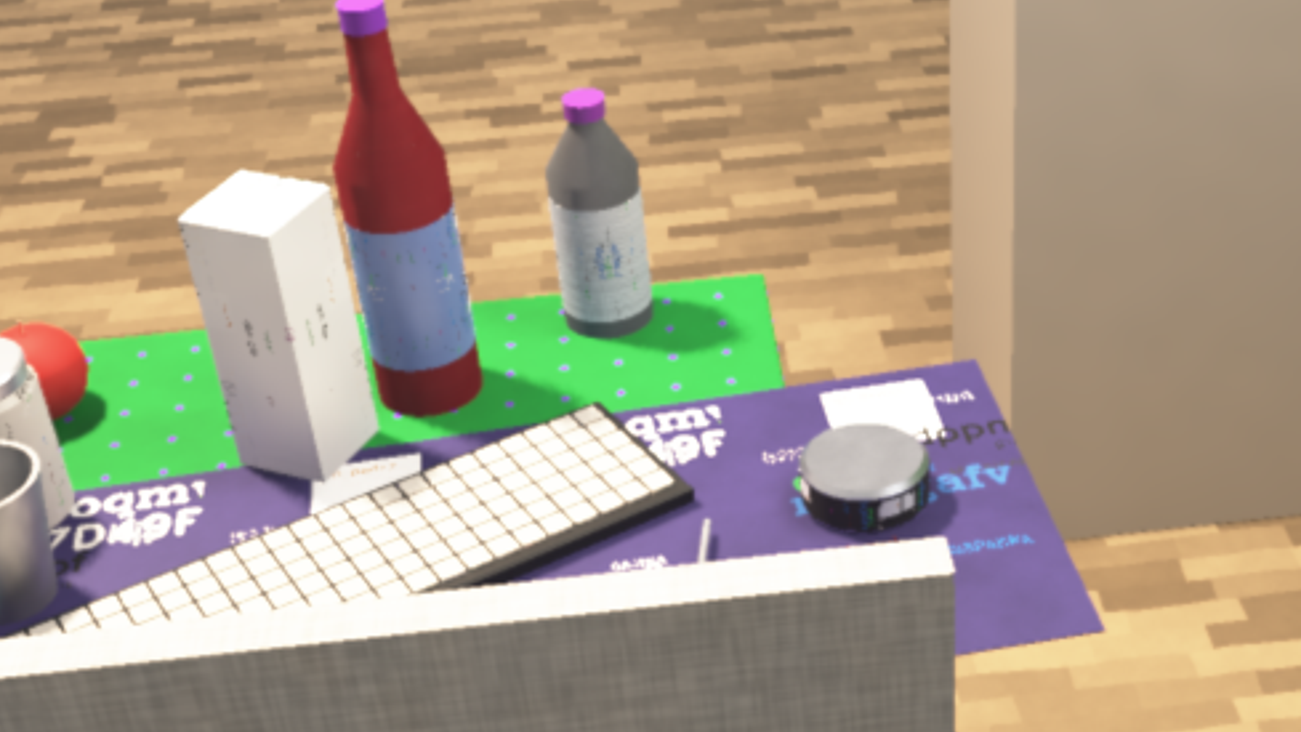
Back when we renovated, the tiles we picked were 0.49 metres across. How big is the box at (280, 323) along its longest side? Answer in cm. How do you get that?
Distance from the camera ≈ 134.1 cm
Endpoints: (245, 173), (322, 480)
Span in the image = √((322 - 245)² + (480 - 173)²) = 317 px
Focal length ≈ 2010 px
Actual span = distance from the camera · span in the image / focal length = 134.1 · 317 / 2010 = 21.1 cm
